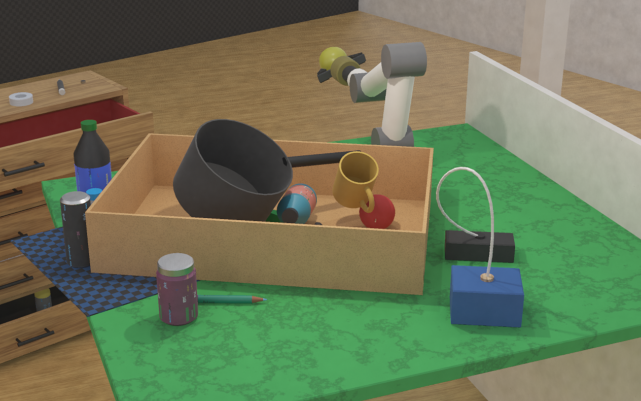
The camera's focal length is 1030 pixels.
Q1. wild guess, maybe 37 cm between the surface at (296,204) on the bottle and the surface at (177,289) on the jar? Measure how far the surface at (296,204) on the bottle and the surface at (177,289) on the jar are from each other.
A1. Estimated: 35 cm.

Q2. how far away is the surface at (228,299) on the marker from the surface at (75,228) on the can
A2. 32 cm

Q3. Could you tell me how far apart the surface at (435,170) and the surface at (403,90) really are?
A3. It's about 28 cm.

